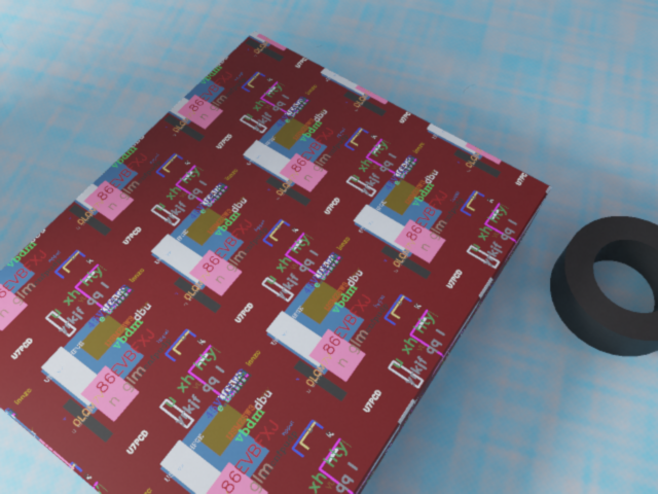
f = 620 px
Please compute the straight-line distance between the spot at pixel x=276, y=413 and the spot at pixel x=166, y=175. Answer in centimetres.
10.2 cm
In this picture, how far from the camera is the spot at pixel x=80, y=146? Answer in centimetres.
29.8 cm
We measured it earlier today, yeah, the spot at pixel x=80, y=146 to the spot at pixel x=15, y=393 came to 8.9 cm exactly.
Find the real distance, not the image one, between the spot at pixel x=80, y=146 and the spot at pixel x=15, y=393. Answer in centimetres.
8.9 cm
